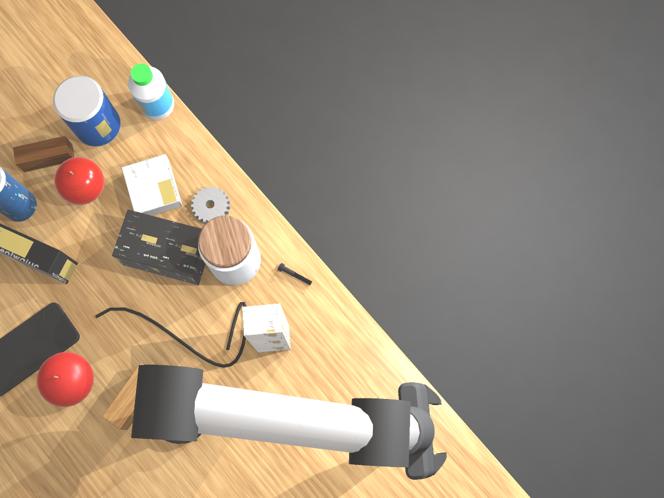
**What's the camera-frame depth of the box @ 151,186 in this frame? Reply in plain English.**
It's 1278 mm away.

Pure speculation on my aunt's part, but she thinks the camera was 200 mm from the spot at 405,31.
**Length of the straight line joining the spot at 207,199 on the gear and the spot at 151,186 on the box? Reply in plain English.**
approx 87 mm

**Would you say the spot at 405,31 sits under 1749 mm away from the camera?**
no

